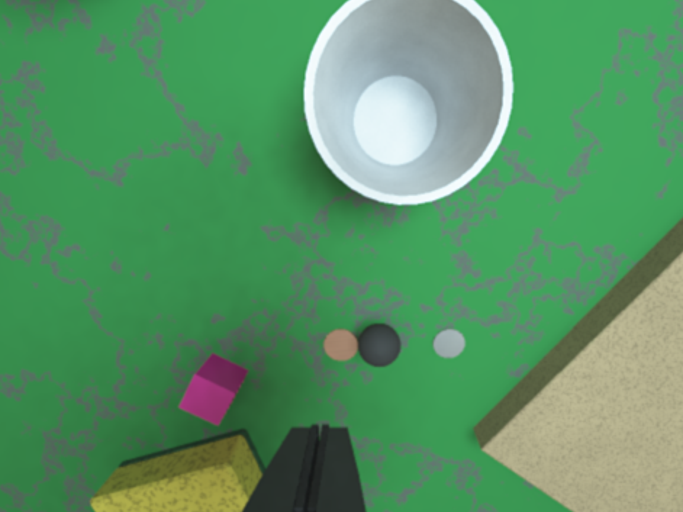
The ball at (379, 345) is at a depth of 0.223 m.
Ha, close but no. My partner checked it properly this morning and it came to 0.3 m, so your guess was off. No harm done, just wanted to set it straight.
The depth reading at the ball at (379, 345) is 0.3 m.
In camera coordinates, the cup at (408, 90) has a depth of 0.282 m.
